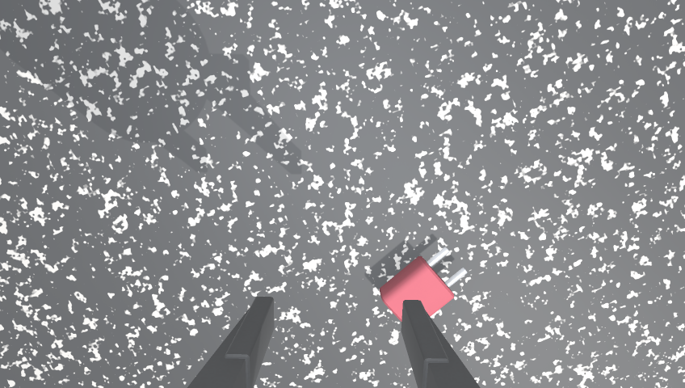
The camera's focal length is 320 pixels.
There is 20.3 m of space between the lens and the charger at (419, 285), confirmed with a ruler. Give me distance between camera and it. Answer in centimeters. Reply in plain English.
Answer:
20.3 m can't be right. It looks like about 20.3 cm.
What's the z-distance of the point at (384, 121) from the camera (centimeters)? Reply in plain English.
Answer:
20.7 cm, roughly.
